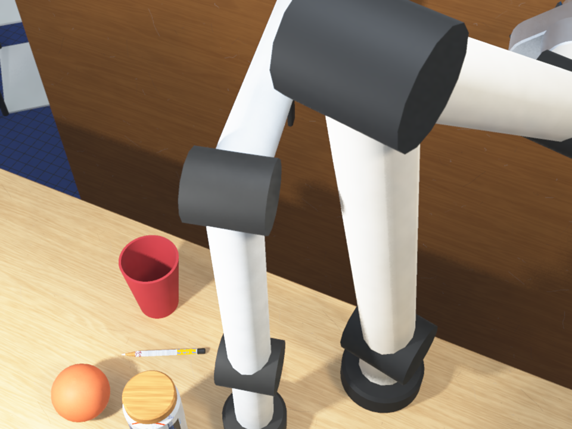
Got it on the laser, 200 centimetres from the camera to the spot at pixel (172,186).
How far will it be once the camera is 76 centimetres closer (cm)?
It works out to 124 centimetres.
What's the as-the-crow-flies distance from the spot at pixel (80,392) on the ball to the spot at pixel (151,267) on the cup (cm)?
The 3D distance between the spot at pixel (80,392) on the ball and the spot at pixel (151,267) on the cup comes to 25.2 centimetres.
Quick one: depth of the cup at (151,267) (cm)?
The cup at (151,267) sits 125.8 centimetres from the camera.
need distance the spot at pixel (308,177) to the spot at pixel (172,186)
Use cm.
Measured point to point, the spot at pixel (308,177) and the spot at pixel (172,186) are 45 centimetres apart.
